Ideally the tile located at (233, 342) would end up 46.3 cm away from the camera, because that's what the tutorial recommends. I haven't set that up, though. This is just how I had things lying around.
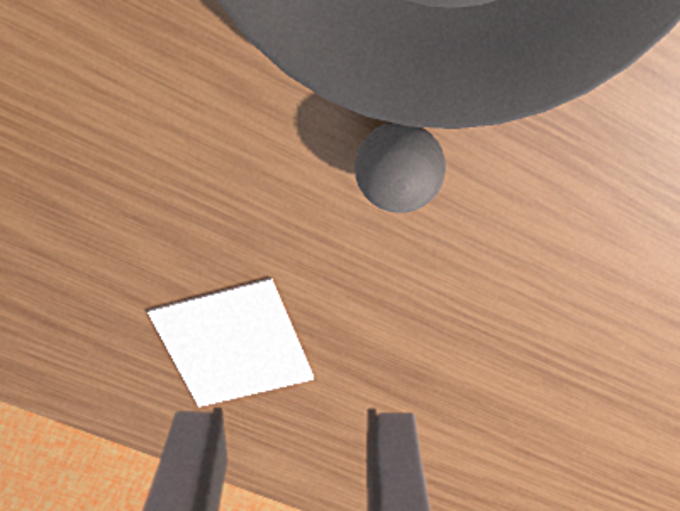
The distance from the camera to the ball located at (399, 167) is 32.4 cm.
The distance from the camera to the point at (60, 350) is 43.1 cm.
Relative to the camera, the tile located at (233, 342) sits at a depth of 42.4 cm.
